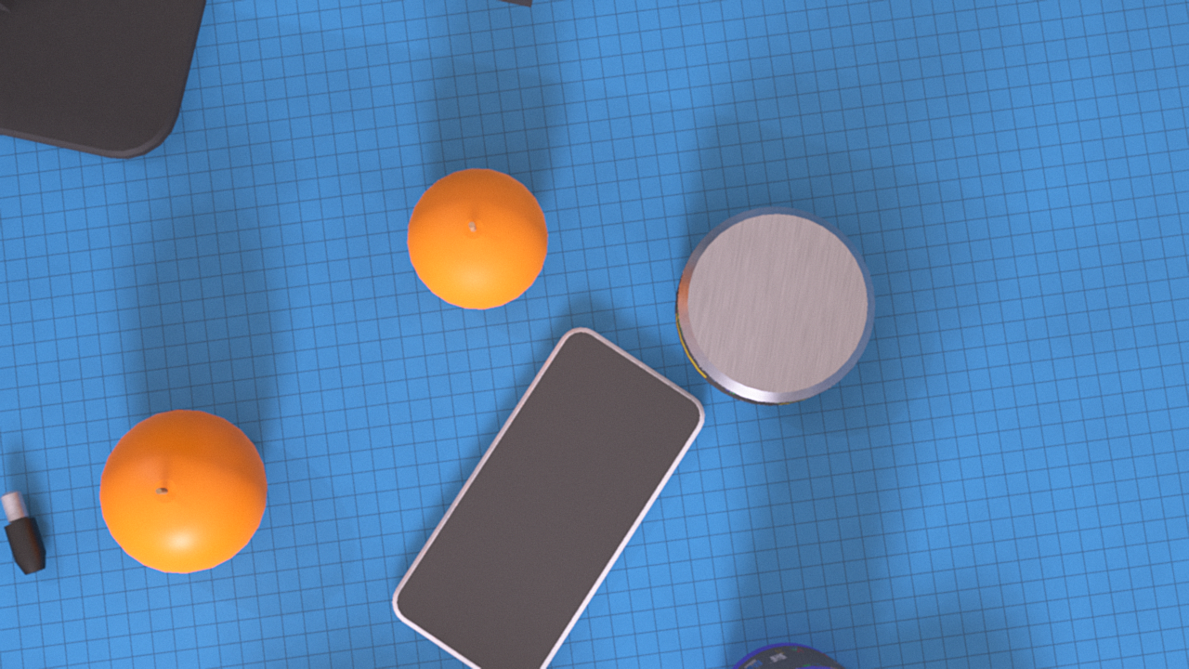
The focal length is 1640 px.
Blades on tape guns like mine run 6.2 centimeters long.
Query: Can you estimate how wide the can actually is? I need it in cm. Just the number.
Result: 8.6
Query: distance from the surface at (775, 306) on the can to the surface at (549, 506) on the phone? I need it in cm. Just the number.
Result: 13.2
